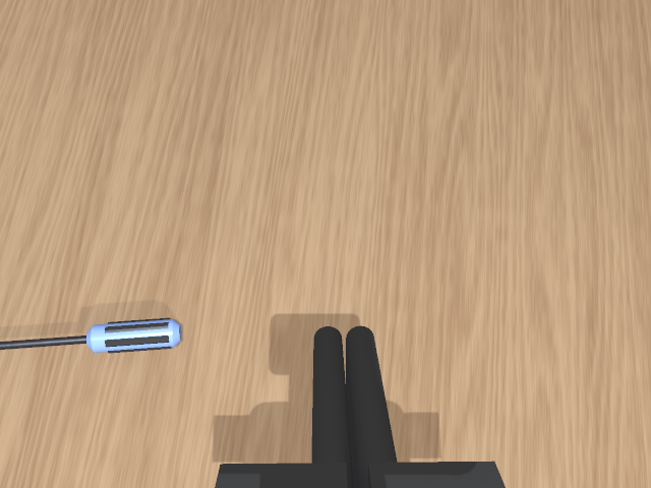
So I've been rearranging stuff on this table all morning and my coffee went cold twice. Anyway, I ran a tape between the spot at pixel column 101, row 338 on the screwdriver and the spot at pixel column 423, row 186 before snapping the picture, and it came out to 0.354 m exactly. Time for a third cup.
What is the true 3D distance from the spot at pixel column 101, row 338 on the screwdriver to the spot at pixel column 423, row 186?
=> 0.354 m.
